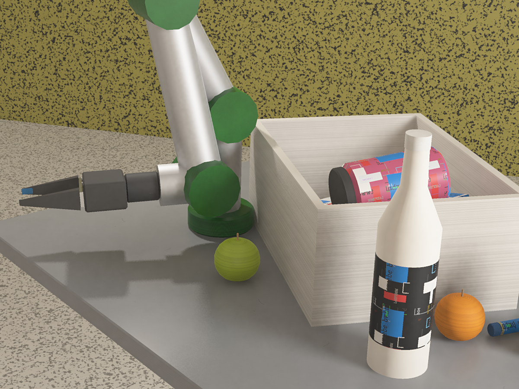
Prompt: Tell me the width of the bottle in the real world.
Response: 74 millimeters

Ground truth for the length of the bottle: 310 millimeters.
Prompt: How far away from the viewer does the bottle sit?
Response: 1103 millimeters

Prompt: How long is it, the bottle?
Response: 310 millimeters

